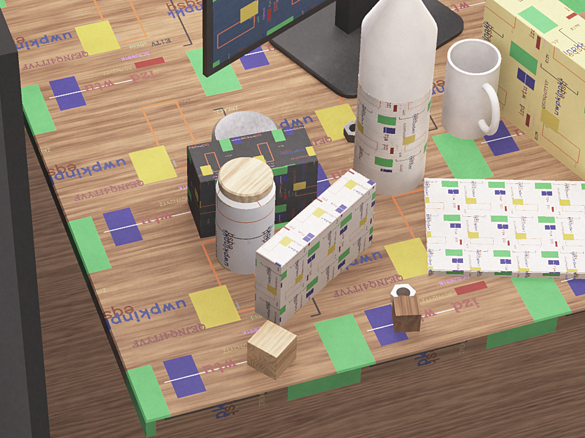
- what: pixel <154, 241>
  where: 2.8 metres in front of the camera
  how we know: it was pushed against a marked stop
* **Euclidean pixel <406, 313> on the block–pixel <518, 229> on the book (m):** 0.21
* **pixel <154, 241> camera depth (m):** 2.8
